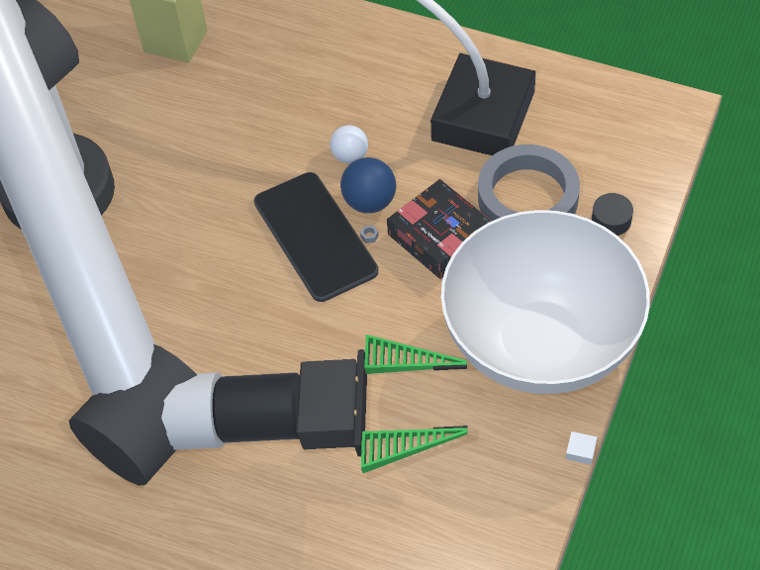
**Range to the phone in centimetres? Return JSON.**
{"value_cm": 142}

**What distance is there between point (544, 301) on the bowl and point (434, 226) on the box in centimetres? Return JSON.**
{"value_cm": 13}

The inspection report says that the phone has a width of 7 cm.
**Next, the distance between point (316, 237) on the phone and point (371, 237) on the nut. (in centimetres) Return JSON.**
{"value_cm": 5}

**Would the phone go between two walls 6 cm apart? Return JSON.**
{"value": false}

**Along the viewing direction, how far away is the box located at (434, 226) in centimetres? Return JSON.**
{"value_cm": 137}

